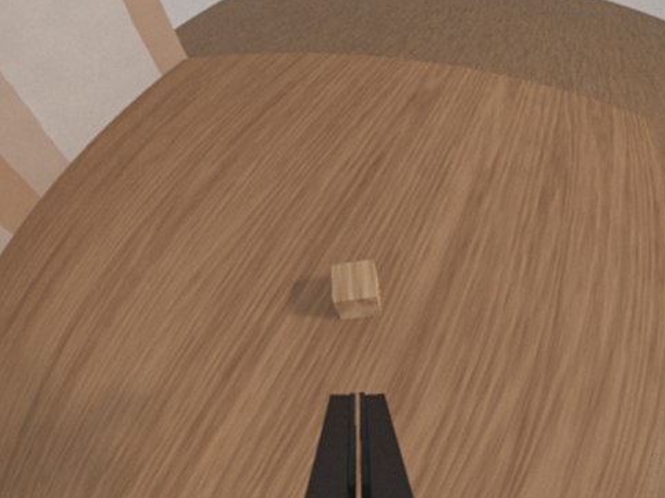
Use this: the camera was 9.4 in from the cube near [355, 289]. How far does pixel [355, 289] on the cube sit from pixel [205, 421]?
~6 in
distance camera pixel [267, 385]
~9.6 in
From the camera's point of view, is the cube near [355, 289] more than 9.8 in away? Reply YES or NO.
NO
